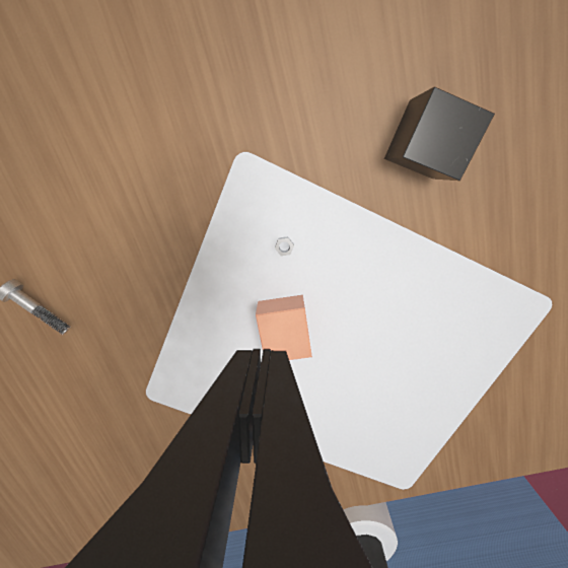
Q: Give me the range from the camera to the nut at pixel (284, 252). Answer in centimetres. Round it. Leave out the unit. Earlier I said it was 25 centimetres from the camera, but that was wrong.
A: 31
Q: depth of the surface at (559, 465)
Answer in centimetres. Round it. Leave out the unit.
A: 41
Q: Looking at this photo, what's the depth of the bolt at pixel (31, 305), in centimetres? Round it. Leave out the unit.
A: 32
